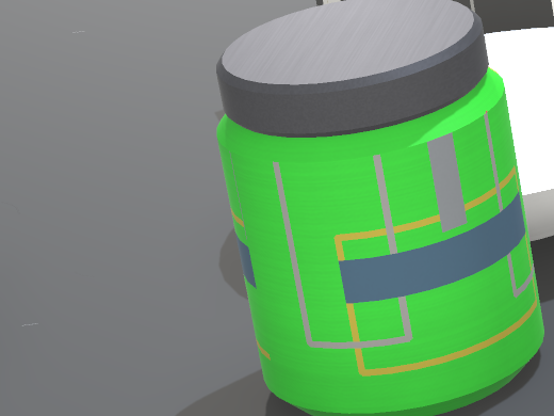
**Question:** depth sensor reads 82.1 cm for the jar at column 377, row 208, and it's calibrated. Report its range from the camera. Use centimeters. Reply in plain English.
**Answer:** The camera sees the jar at column 377, row 208 at a depth of 82.1 centimetres.

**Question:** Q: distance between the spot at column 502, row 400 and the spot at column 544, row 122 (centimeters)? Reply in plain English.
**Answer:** The distance from the spot at column 502, row 400 to the spot at column 544, row 122 is 17.6 centimetres.

